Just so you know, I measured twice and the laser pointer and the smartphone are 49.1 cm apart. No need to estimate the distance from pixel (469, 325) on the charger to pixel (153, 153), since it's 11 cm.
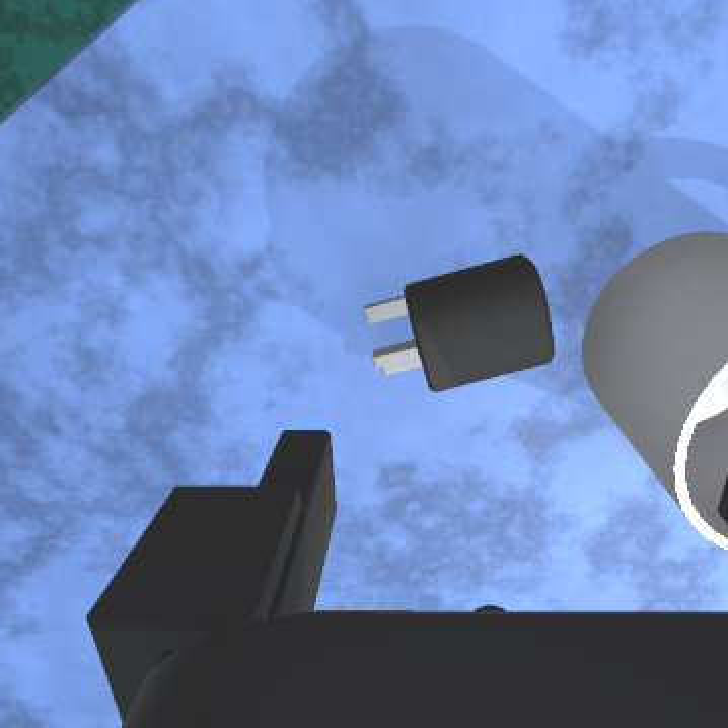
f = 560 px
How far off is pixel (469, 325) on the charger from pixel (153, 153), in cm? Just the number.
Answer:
11
